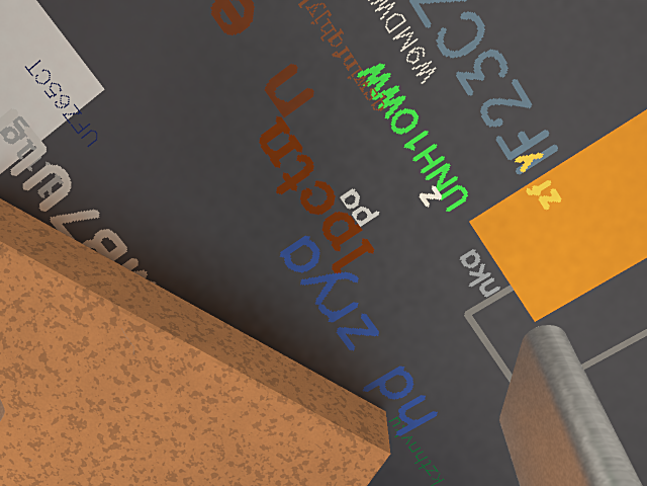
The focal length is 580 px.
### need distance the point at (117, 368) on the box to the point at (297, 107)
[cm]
They're about 9.1 centimetres apart.

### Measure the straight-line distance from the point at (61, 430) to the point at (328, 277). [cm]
9.3 centimetres

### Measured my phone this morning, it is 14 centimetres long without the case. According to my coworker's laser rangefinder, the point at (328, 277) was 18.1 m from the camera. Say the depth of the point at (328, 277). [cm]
It looks closer to 18.1 centimetres, so I'd double-check that 18.1 m.

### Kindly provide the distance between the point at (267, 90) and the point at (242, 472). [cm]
Estimated: 11.3 centimetres.

